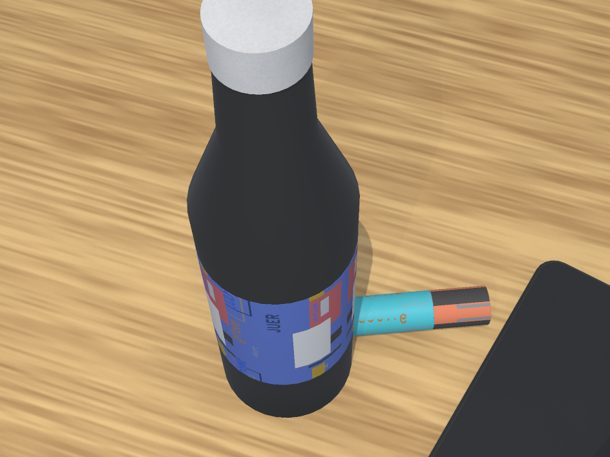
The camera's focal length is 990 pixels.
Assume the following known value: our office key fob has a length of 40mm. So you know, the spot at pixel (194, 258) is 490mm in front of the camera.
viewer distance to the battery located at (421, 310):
454mm.
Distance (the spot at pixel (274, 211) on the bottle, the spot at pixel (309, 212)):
12mm.
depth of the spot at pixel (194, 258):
490mm.
